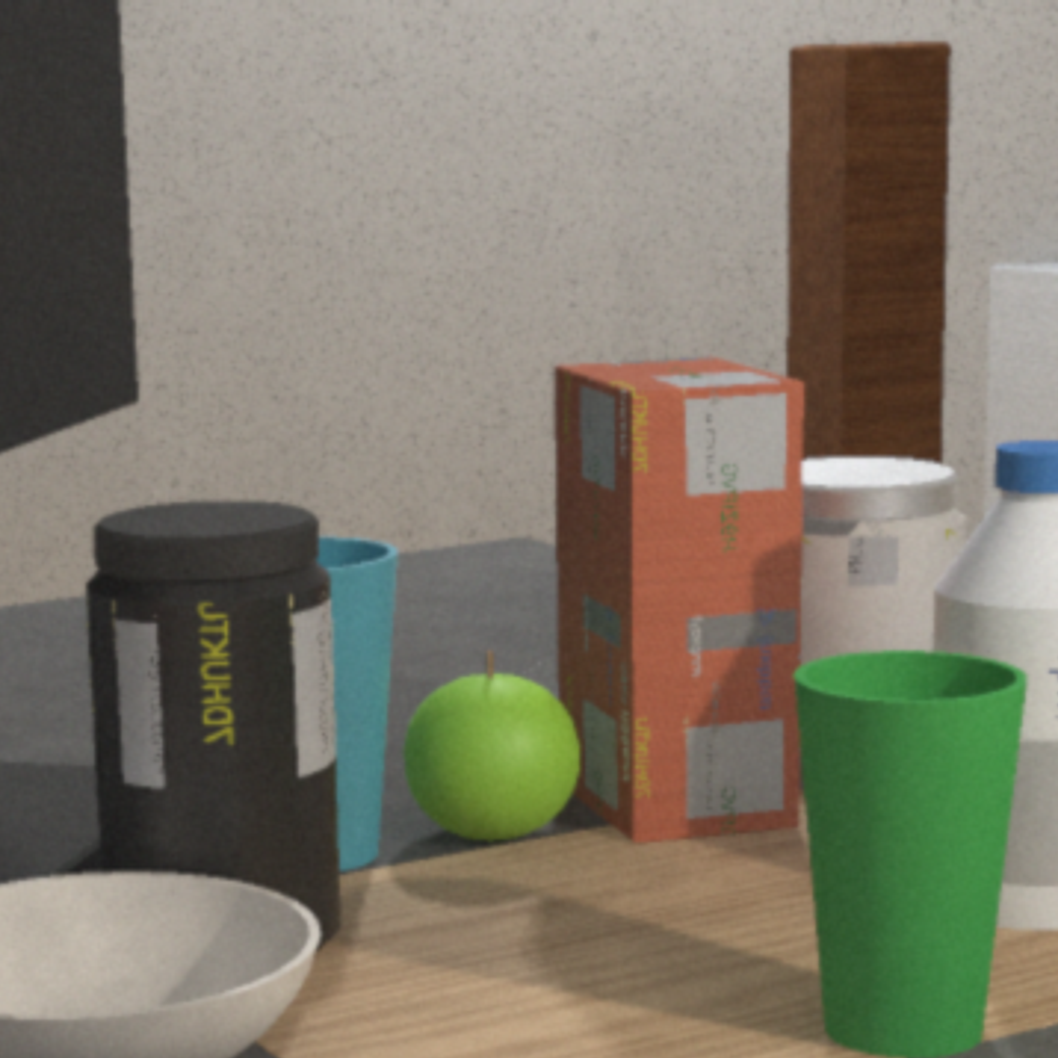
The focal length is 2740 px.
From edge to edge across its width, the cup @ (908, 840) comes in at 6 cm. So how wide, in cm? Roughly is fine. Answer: 6 cm
